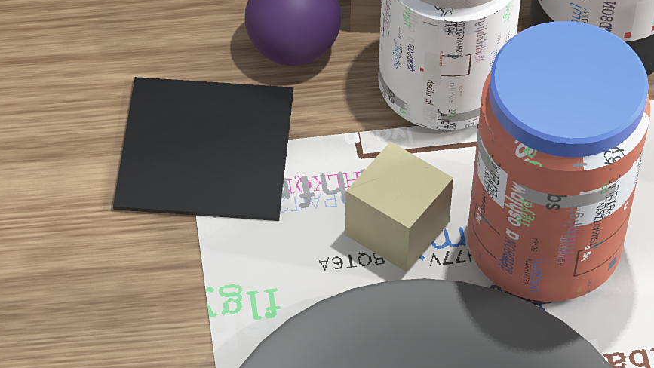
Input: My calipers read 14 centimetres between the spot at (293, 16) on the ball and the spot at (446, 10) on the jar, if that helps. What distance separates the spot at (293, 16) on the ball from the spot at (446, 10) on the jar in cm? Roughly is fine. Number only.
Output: 14
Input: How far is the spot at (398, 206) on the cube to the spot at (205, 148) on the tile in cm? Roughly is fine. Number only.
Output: 17
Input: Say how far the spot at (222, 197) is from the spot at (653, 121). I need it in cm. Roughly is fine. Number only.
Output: 32
